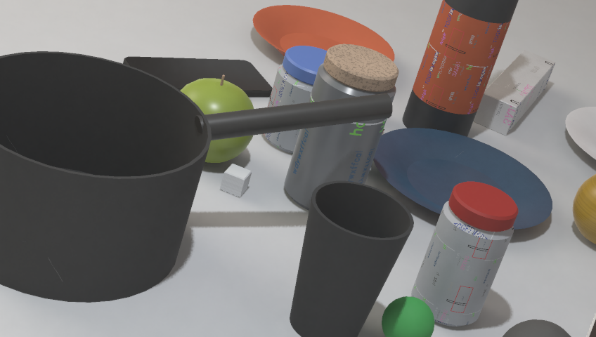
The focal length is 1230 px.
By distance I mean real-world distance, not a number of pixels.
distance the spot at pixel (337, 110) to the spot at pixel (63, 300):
11.1 in.
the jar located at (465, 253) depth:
39.6 in.
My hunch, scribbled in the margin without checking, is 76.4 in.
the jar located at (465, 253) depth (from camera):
39.6 in.
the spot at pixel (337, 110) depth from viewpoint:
41.2 in.
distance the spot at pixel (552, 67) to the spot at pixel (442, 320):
23.7 in.
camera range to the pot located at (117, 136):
42.6 in.
